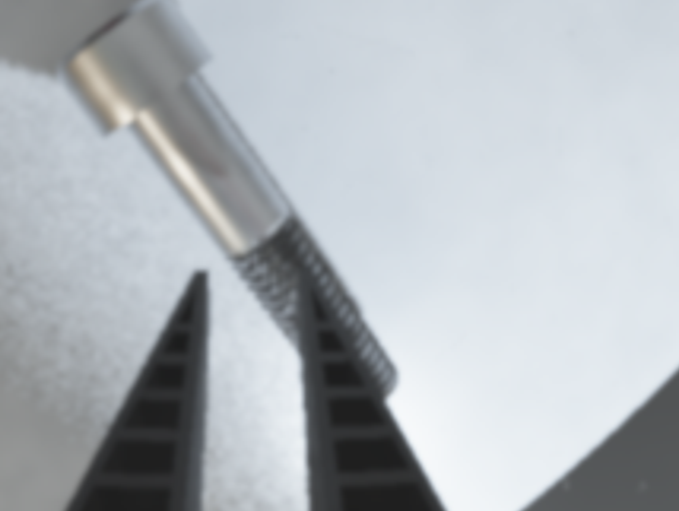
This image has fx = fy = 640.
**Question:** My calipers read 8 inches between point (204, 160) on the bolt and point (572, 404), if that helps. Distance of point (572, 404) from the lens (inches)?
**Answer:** 10.9 inches

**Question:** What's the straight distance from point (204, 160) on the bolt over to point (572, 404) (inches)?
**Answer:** 8 inches

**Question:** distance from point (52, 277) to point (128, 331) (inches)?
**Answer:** 1.3 inches

